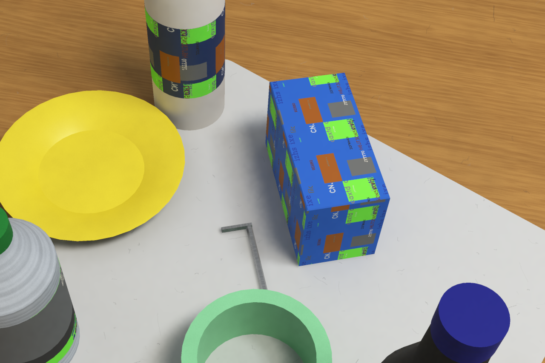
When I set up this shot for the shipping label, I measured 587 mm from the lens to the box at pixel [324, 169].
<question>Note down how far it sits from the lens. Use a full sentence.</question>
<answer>The range from the camera to the box at pixel [324, 169] is 587 mm.</answer>
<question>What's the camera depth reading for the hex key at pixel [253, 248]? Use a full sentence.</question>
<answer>The camera is separated from the hex key at pixel [253, 248] by 629 mm.</answer>
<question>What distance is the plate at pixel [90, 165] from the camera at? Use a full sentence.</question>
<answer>The camera sees the plate at pixel [90, 165] at a depth of 668 mm.</answer>
